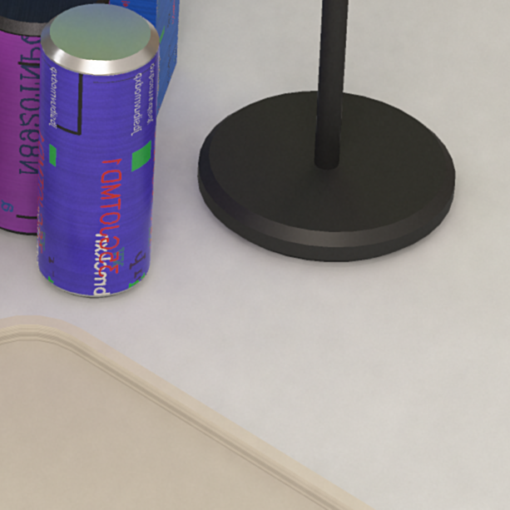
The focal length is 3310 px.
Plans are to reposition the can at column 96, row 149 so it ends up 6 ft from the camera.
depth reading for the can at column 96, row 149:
5 ft
